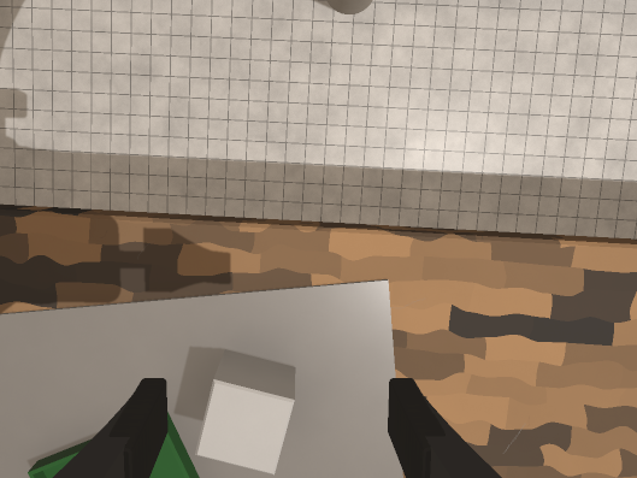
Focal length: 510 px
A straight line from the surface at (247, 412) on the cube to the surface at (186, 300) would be 7.2 cm long.
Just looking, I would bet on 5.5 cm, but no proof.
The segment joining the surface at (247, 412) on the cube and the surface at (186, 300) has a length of 7.2 cm.
